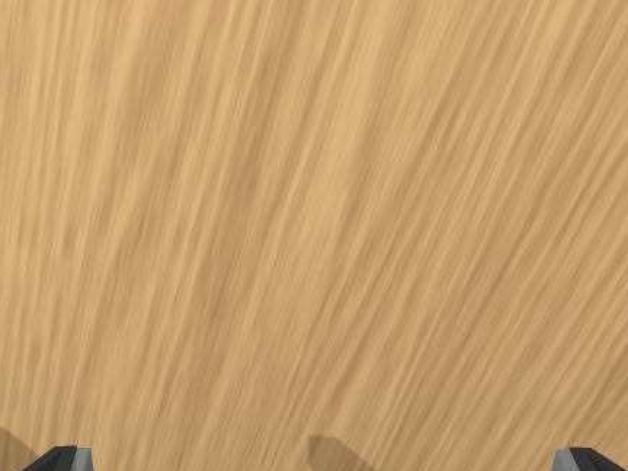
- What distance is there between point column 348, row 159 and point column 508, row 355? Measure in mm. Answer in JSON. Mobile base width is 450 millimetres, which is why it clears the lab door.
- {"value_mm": 65}
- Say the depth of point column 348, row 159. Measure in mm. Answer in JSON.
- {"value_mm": 156}
